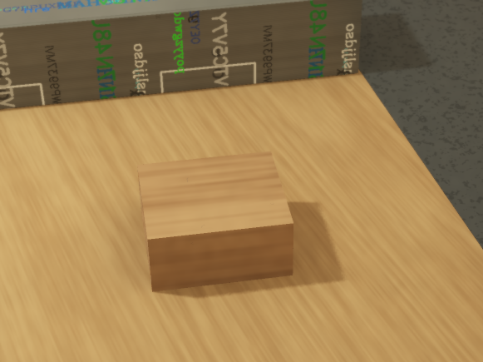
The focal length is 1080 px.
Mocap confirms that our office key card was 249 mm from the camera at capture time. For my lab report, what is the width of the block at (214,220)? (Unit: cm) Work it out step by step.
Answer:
Distance from the camera ≈ 34.5 cm
Edge pixels: (144, 228), (289, 211)
Size in the image = sqrt((289 - 144)^2 + (228 - 211)^2) = 146 px
Actual size = distance from the camera * size in the image / focal length = 34.5 * 146 / 1080 = 4.7 cm
